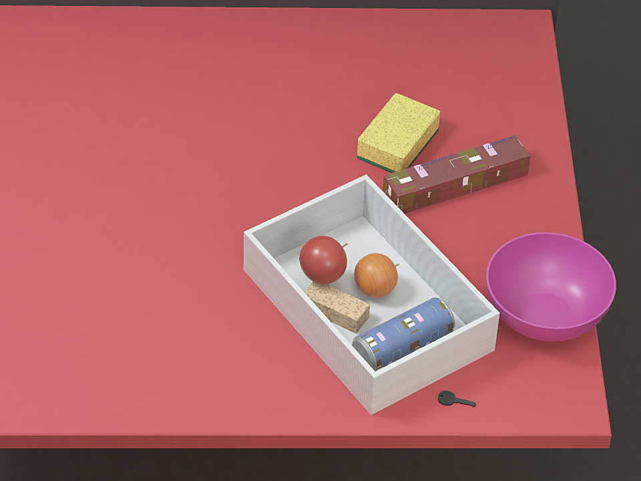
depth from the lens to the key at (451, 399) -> Roughly 289 cm.
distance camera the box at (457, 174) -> Roughly 312 cm.
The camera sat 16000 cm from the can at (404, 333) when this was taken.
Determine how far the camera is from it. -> That 16000 cm doesn't fit this picture. I'd estimate 290 cm.
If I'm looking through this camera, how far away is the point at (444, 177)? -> Roughly 312 cm.
